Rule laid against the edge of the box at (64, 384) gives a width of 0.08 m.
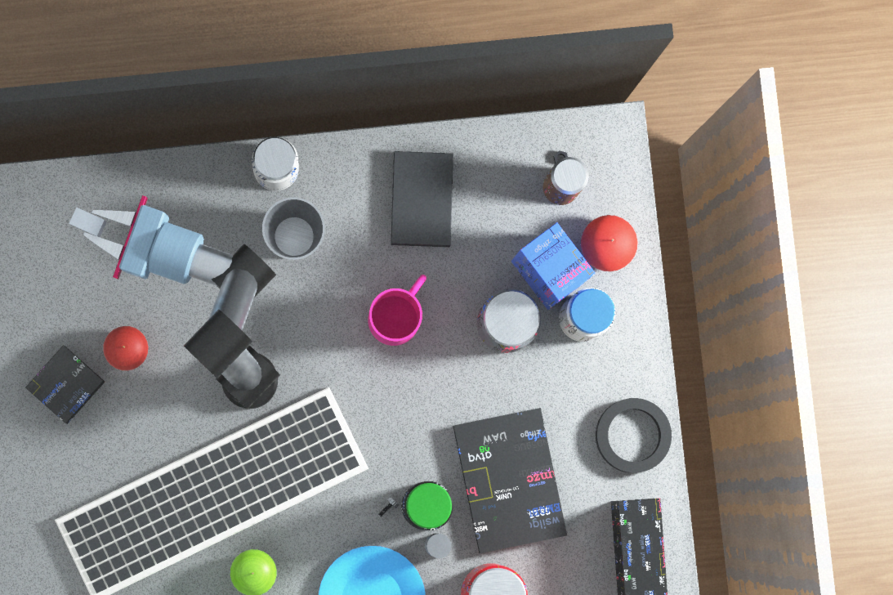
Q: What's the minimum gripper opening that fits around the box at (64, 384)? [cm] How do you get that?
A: Actual size = 8.0 cm (from the question)
Answer: 8.0 cm
